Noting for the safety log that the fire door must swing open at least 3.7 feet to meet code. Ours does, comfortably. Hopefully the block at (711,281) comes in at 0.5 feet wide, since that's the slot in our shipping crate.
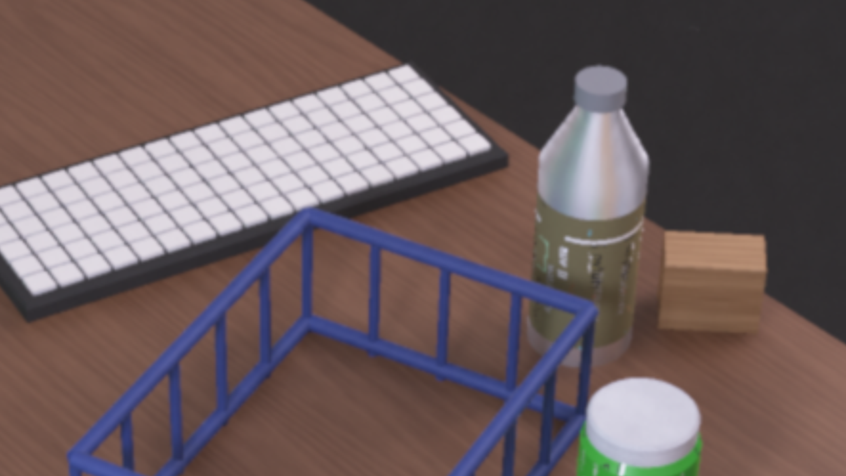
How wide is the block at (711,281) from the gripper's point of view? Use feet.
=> 0.2
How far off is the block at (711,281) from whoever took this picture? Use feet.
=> 5.6
